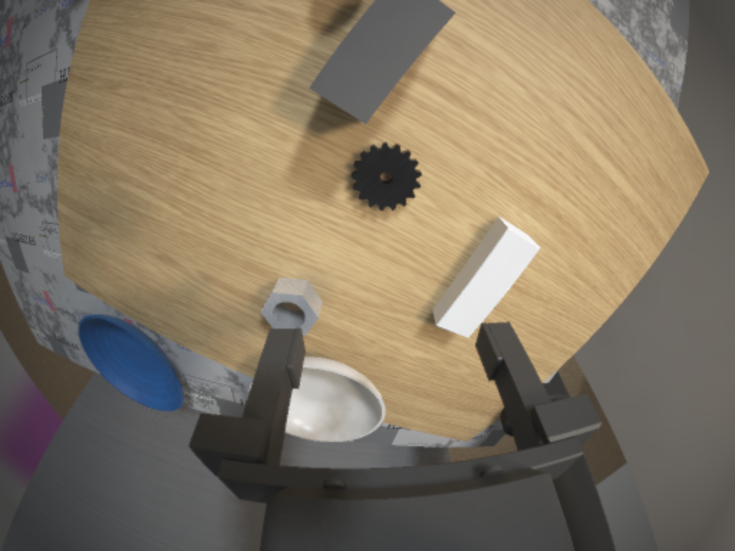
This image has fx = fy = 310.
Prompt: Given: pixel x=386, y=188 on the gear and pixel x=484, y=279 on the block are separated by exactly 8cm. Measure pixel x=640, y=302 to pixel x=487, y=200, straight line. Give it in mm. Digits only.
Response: 435

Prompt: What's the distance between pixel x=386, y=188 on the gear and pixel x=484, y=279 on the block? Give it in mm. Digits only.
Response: 80

